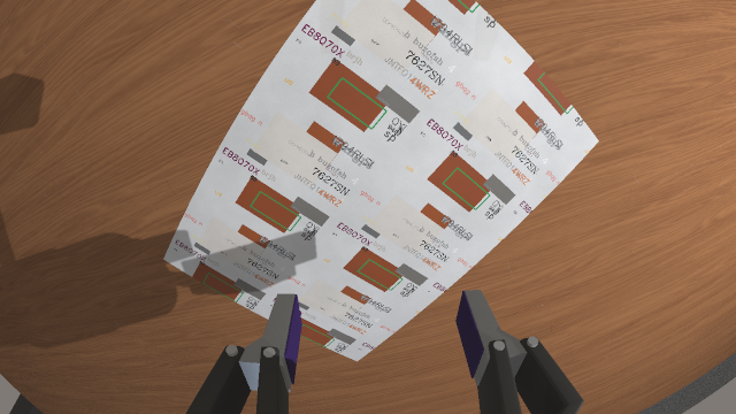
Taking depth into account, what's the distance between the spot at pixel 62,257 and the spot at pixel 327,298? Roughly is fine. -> 0.28 meters
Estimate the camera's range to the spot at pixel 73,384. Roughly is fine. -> 0.41 meters
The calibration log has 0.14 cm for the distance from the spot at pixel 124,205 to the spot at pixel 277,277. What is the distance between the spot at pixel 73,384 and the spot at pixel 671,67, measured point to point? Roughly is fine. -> 0.89 meters
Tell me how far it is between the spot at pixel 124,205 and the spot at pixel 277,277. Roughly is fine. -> Roughly 0.14 meters. The 0.14 cm figure must have the wrong number or unit.
